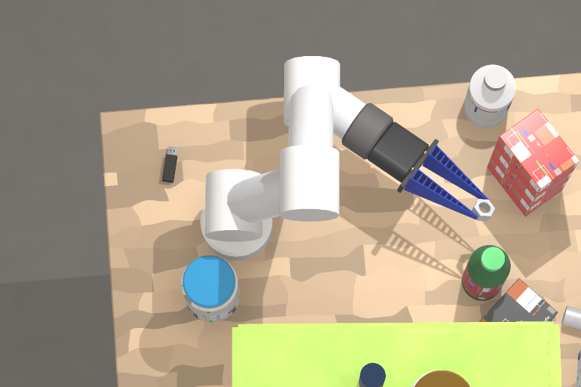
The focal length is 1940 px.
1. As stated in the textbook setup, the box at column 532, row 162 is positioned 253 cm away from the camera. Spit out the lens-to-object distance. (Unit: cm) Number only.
253
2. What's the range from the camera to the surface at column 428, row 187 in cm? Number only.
256
